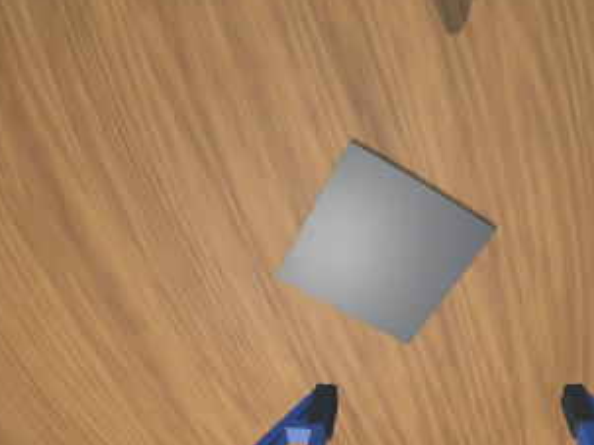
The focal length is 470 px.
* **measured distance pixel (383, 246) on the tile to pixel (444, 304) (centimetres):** 5.6
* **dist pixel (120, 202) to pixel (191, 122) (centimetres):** 7.5
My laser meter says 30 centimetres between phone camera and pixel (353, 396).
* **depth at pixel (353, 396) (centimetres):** 30
